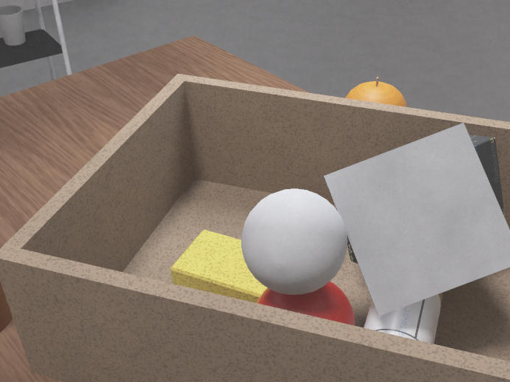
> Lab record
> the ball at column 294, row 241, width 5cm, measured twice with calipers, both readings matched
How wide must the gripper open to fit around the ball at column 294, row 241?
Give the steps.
Actual size ≈ 5.0 cm (as stated)
There's nothing to calculate: the width is 5.0 cm.
